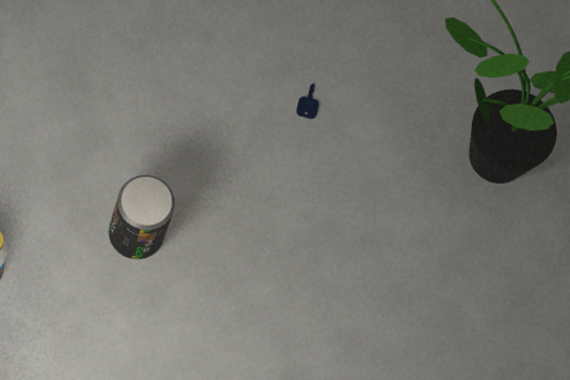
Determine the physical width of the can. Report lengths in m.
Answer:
That'd be about 0.06 m.
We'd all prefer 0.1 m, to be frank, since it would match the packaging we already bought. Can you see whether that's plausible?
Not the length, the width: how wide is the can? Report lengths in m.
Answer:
Approximately 0.06 m.
